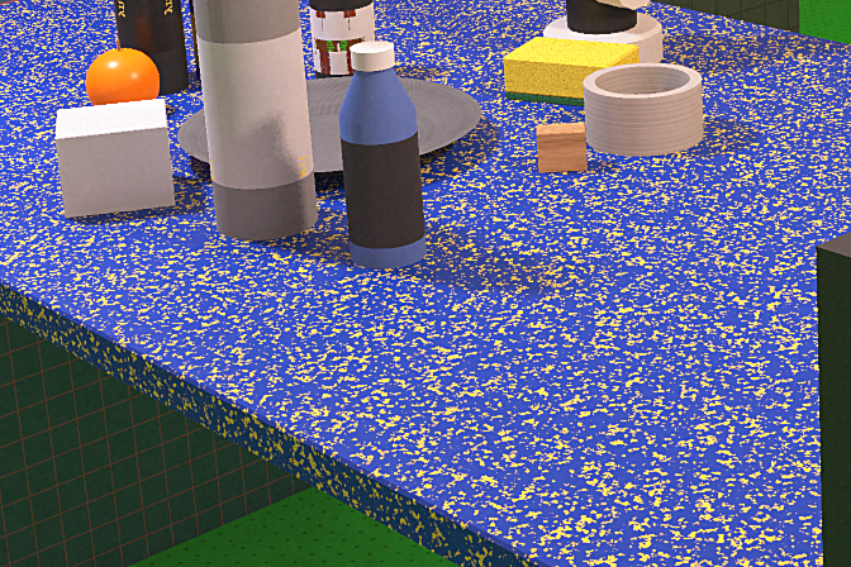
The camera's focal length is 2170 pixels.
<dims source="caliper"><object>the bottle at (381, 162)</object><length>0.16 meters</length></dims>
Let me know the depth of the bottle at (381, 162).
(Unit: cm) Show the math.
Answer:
Physical span = 16.0 cm (given)
Edges: (371, 41), (389, 268)
Span in the image = sqrt((389 - 371)^2 + (268 - 41)^2) = 228 px
Distance from the camera = focal length * physical span / span in the image = 2170 * 16.0 / 228 = 152.3 cm
